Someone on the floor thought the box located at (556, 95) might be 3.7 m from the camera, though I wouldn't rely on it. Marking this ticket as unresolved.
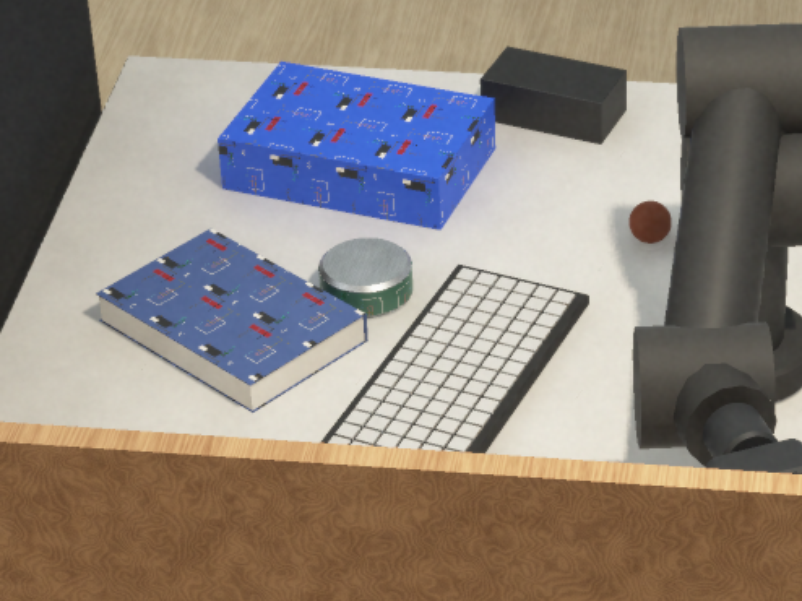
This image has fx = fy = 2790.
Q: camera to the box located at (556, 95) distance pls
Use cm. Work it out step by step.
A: Real size ≈ 14.7 cm
Edges: (480, 80), (625, 109)
Size in the image = √((625 − 480)² + (109 − 80)²) = 148 px
Depth = focal length × real size / size in the image = 2790 × 14.7 / 148 = 277.1 cm
